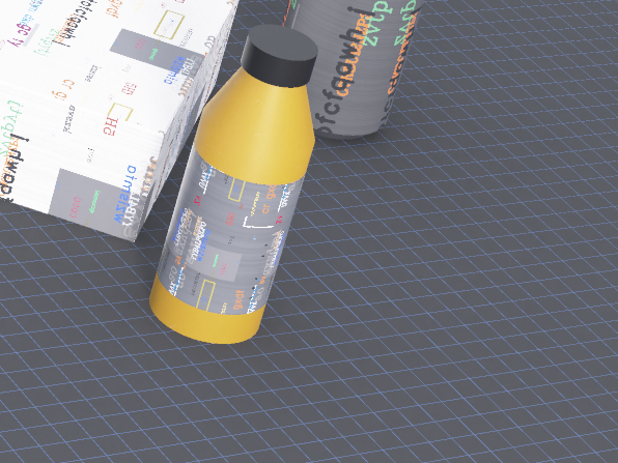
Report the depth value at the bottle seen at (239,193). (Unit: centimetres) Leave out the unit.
151

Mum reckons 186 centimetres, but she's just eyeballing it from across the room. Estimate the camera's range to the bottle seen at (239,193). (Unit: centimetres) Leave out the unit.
151

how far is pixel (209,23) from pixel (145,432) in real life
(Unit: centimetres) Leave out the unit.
27

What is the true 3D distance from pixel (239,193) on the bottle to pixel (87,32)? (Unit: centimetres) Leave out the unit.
16

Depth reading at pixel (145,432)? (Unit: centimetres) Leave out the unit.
148

